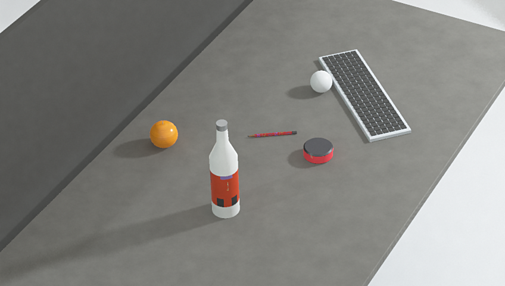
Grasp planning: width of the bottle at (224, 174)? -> That'd be about 0.07m.
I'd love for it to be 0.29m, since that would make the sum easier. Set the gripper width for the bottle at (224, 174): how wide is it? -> Close to 0.07m.
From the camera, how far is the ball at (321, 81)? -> Approximately 4.05m.
